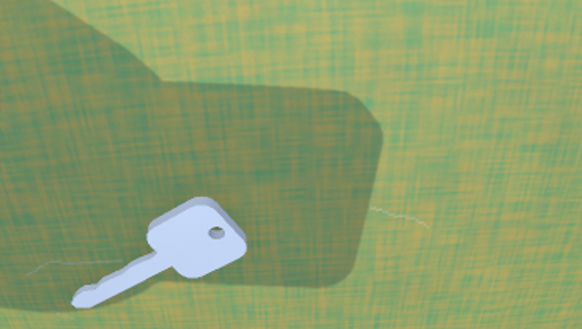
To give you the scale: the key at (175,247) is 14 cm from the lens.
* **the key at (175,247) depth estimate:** 14 cm.
